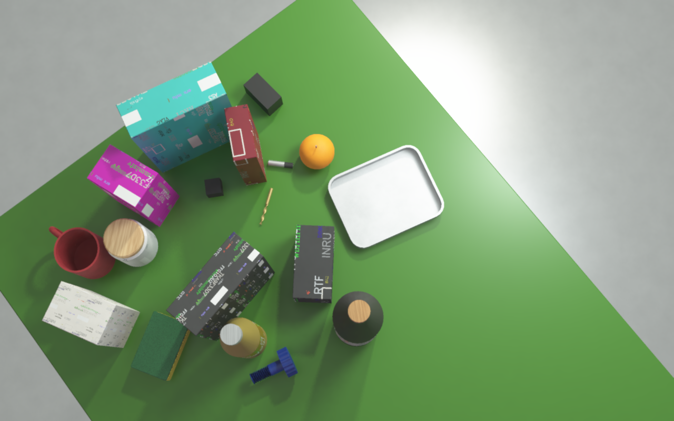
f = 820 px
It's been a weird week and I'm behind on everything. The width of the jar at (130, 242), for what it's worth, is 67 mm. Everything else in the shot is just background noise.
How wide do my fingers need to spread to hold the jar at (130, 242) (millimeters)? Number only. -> 67
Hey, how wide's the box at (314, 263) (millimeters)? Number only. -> 63
